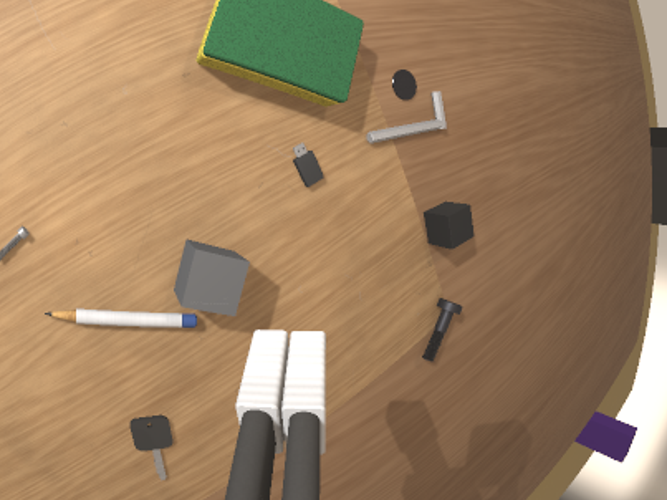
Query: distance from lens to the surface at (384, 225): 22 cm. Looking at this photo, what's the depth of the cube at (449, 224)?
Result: about 21.8 cm
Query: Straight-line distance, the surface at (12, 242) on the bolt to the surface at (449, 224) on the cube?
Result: about 22.3 cm
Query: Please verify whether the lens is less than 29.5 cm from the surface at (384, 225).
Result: yes
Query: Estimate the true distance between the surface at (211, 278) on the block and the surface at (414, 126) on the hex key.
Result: about 14.1 cm
